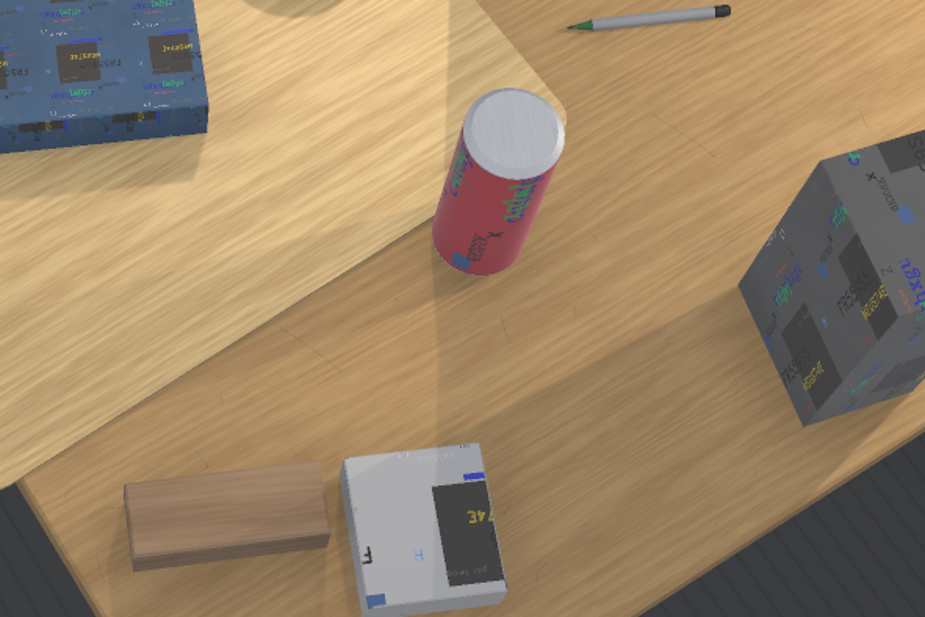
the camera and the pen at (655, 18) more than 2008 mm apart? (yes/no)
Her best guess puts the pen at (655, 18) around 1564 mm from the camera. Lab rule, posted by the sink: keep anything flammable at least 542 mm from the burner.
No
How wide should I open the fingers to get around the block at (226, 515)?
46 mm
